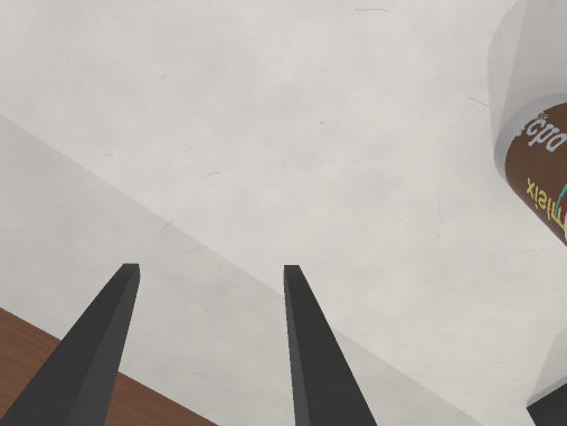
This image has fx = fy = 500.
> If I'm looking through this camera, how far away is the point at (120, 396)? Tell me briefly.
The depth of the point at (120, 396) is 22.7 inches.
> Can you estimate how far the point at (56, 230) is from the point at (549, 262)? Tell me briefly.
The 3D distance between the point at (549, 262) and the point at (56, 230) comes to 12.5 inches.
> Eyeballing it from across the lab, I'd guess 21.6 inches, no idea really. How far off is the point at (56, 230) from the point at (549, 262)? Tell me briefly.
The point at (549, 262) and the point at (56, 230) are 12.5 inches apart.
